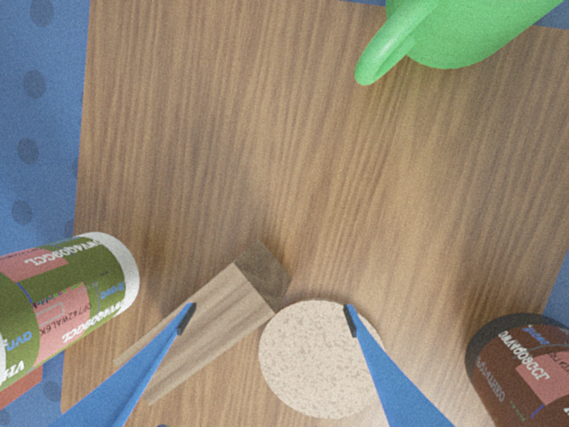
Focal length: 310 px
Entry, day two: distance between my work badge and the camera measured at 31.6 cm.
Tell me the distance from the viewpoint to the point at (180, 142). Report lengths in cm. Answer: 22 centimetres
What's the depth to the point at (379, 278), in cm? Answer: 20.8 centimetres
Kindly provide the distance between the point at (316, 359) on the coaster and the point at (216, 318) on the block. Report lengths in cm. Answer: 8.8 centimetres
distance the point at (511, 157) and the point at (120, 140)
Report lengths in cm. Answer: 25.7 centimetres
